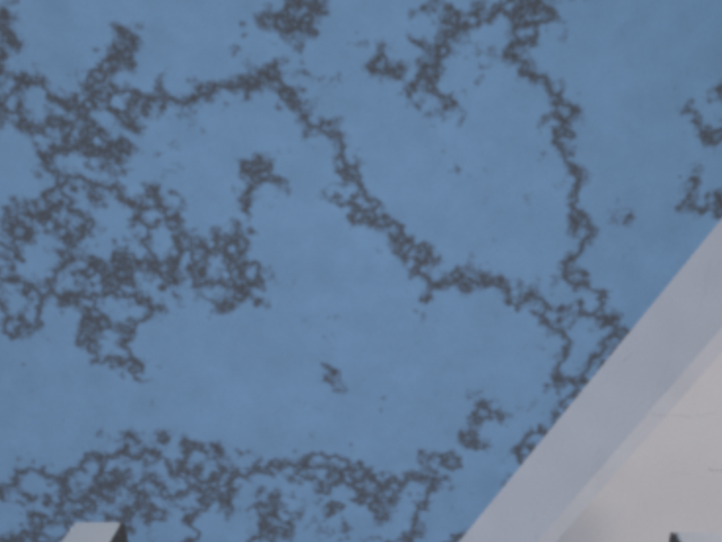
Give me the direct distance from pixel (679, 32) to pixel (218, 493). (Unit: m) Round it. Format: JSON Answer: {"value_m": 1.1}
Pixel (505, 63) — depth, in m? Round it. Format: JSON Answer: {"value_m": 0.97}
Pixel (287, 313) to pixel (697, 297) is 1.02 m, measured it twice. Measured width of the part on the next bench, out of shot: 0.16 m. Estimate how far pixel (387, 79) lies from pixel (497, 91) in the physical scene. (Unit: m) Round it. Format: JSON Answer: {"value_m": 0.16}
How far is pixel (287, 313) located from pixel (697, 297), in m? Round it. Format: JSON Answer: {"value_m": 1.02}
